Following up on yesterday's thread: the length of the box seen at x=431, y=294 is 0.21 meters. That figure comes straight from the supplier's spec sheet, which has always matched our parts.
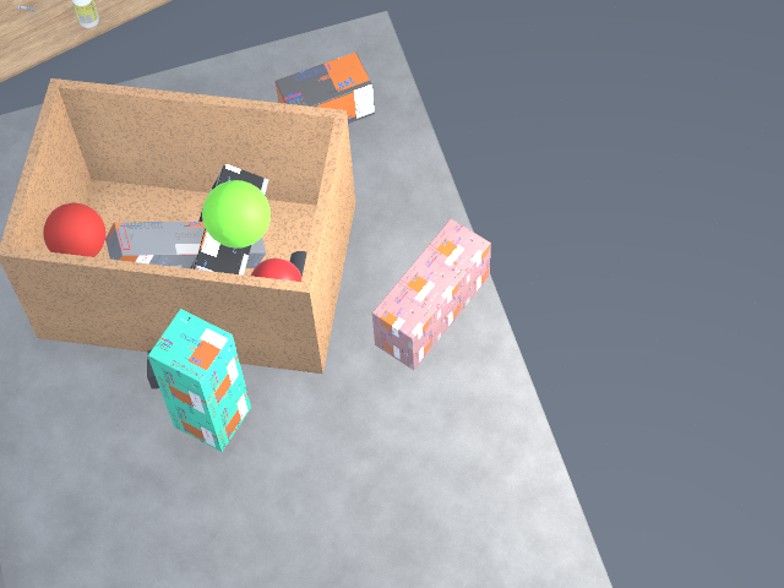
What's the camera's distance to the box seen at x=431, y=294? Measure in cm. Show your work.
Actual span ≈ 21.0 cm (as stated)
Endpoints: (385, 351), (478, 235)
Span in the image = √((478 - 385)² + (351 - 235)²) = 149 px
Focal length ≈ 1660 px
Distance from the camera = focal length · actual span / span in the image = 1660 · 21.0 / 149 = 234.0 cm
